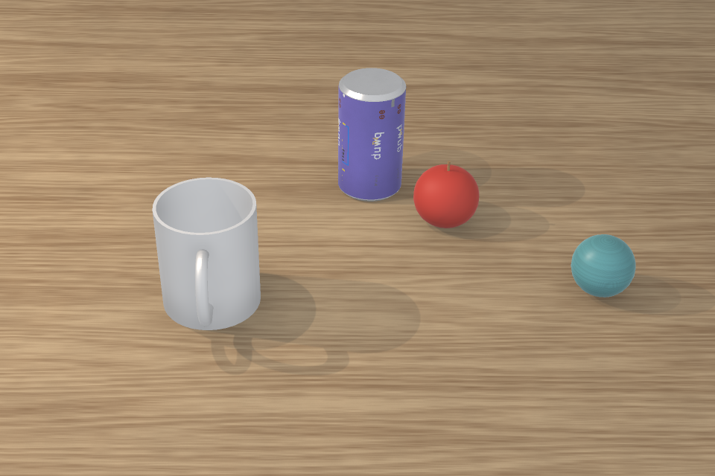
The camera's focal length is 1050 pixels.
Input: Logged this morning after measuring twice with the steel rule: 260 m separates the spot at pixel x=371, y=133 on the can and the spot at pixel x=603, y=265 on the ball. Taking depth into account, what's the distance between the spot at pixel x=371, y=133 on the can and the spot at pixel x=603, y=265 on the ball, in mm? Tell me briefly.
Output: That 260 m doesn't fit this picture. I'd estimate 260 mm.
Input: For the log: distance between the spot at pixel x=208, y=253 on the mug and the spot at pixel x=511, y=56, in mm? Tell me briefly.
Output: approx 638 mm
